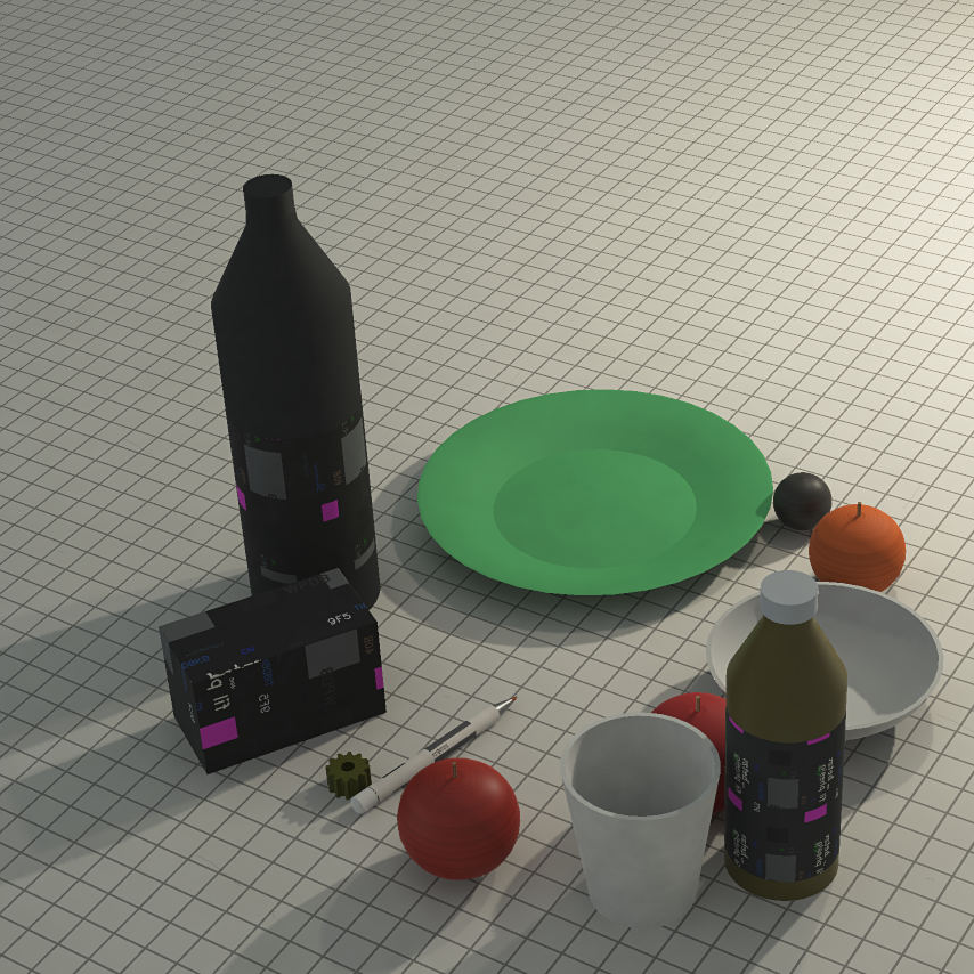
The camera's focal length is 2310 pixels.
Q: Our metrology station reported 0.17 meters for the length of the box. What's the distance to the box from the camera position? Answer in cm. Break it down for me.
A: Actual size ≈ 17.0 cm, as given
Edges: (172, 704), (378, 635)
Size in the image = √((378 − 172)² + (704 − 635)²) = 217 px
Distance from the camera = focal length × actual size / size in the image = 2310 × 17.0 / 217 = 181.0 cm
